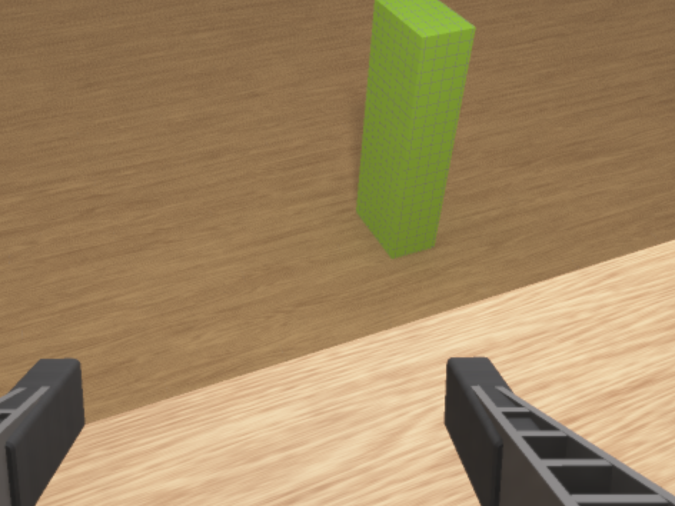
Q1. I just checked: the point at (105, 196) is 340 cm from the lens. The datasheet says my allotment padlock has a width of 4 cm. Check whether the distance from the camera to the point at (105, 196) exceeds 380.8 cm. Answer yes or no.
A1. no

